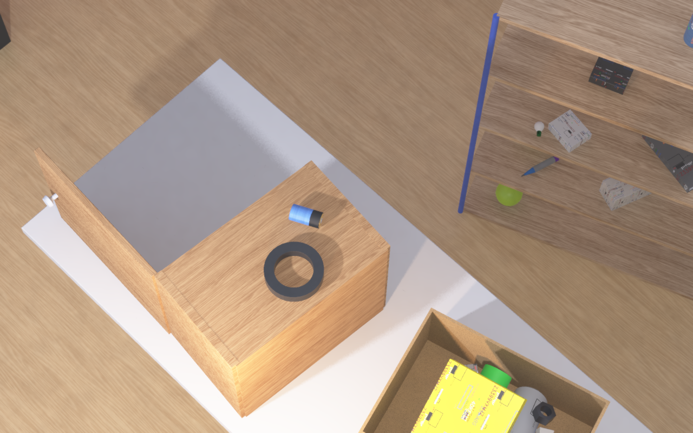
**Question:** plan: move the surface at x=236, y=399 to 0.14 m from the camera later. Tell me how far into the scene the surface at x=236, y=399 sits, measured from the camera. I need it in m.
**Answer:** Roughly 2.88 m

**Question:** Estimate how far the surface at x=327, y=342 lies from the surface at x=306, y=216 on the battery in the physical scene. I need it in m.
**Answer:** Roughly 0.33 m

